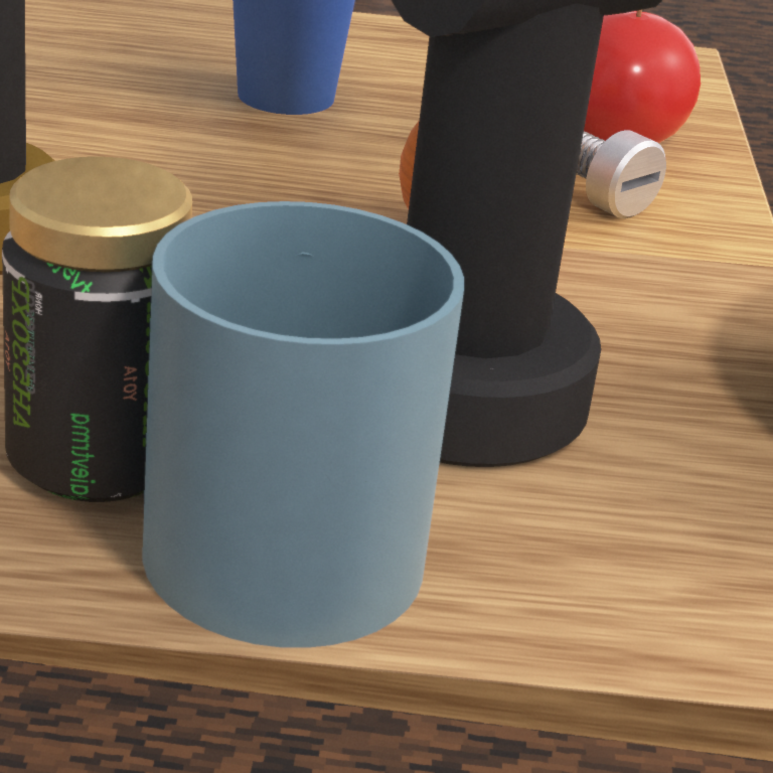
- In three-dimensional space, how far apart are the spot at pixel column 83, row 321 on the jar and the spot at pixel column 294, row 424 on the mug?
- Roughly 90 mm.
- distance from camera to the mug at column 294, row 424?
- It's 459 mm away.
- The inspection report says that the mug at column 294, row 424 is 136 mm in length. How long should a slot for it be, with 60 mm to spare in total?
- Going by the figure you gave, it's 196 mm.
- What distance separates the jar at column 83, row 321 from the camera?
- Depth: 514 mm.
